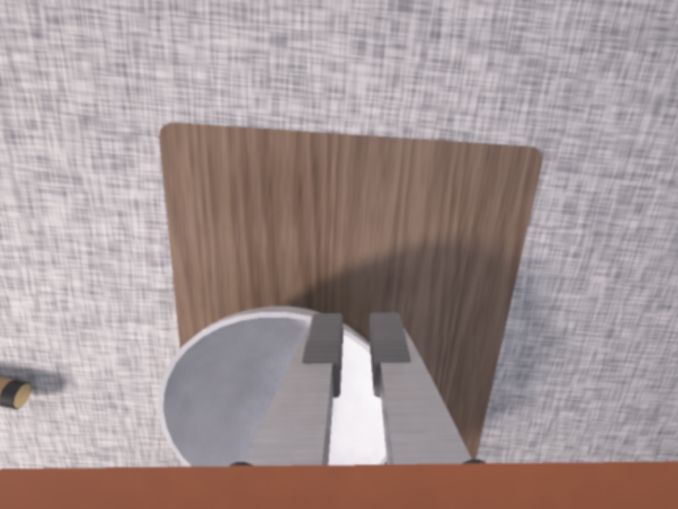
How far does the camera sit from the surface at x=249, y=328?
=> ~27.2 centimeters
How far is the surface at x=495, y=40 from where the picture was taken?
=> ~22 centimeters
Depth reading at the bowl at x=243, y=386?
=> ~29.5 centimeters
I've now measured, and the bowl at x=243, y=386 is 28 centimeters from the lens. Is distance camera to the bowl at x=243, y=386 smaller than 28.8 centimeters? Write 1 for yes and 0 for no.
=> 1
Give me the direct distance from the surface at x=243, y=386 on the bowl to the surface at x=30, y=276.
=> ~14.5 centimeters
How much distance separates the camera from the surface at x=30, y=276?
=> ~26.1 centimeters
